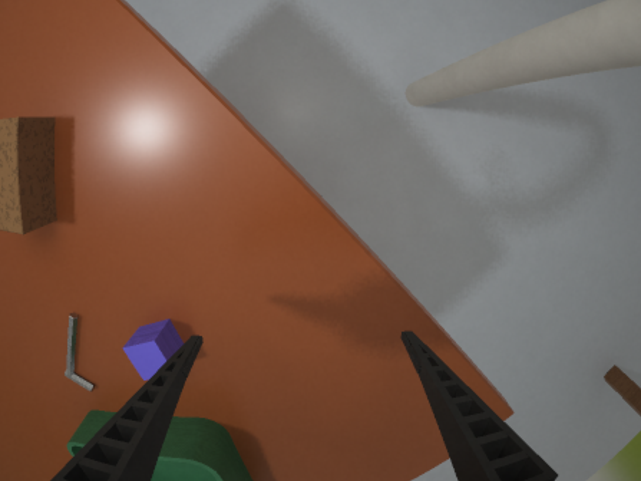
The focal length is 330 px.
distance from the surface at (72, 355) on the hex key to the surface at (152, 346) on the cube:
12 centimetres
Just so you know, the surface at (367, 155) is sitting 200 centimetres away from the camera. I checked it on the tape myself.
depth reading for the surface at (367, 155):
200 centimetres
